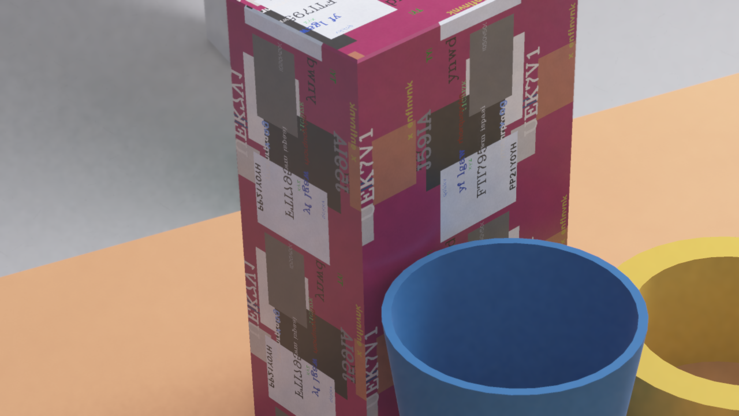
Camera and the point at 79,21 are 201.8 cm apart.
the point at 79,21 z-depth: 201.8 cm
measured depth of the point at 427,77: 46.9 cm
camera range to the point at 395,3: 47.5 cm
